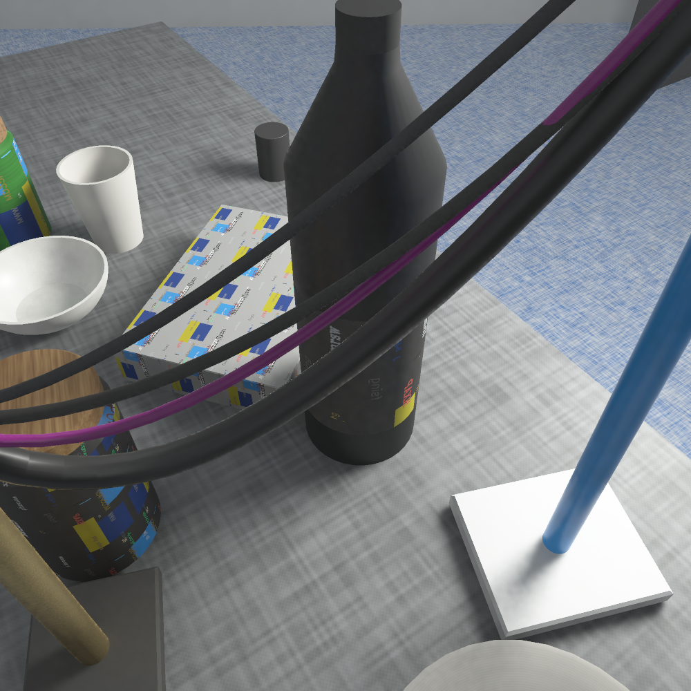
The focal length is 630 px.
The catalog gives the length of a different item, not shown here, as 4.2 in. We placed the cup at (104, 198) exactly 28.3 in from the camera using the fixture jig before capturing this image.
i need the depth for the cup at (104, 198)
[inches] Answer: 28.3 in
